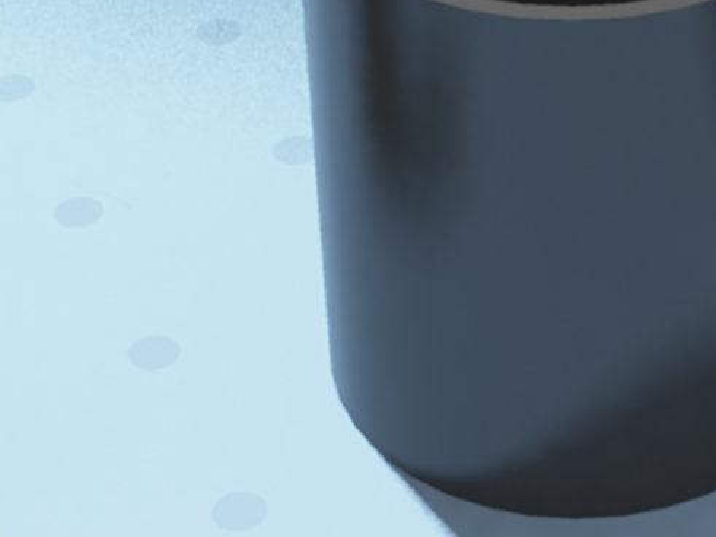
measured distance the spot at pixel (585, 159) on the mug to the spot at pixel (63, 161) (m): 0.149
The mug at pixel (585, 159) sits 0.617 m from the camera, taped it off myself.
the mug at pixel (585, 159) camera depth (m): 0.617
